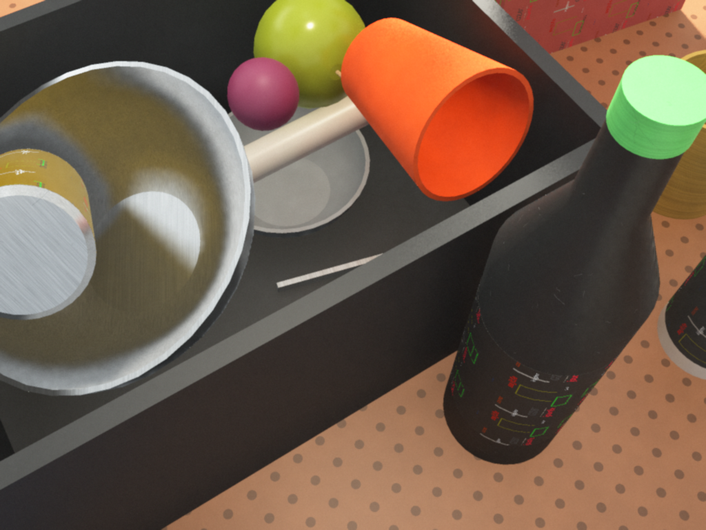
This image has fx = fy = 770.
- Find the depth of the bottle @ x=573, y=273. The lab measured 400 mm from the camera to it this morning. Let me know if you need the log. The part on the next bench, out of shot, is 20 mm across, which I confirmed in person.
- 400 mm.
